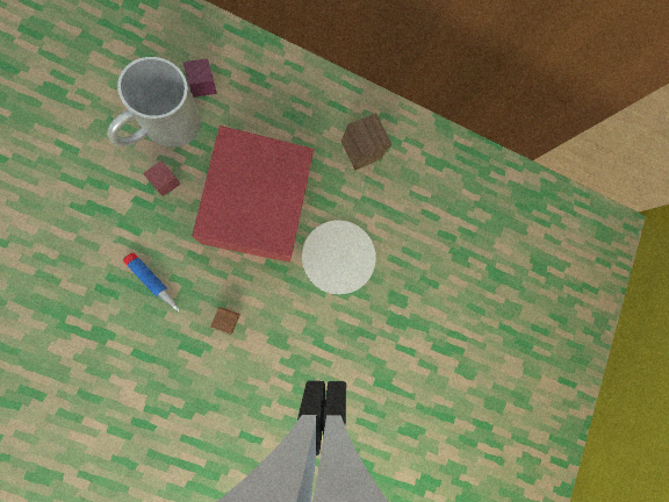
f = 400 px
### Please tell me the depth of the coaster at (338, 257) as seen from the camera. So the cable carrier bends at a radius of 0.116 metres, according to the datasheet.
Its depth is about 0.511 metres.

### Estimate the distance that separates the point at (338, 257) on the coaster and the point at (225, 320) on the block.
0.157 metres

